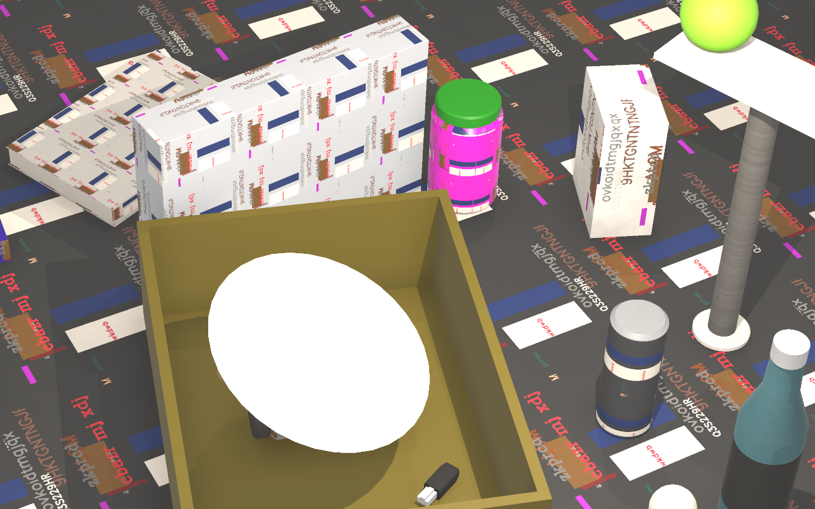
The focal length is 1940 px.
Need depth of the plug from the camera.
1.74 meters

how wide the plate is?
0.21 meters

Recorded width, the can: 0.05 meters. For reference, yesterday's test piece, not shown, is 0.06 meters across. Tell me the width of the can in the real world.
0.05 meters

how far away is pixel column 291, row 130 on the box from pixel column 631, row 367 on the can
0.39 meters

